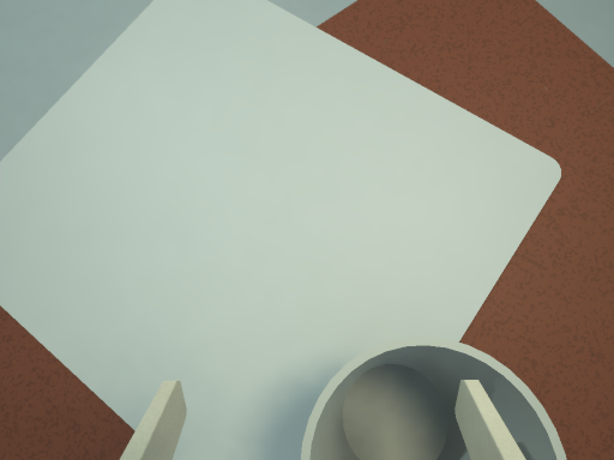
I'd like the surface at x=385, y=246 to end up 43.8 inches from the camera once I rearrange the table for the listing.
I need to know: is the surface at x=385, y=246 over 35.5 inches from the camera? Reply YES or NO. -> NO
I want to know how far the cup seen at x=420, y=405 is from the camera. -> 7.6 inches
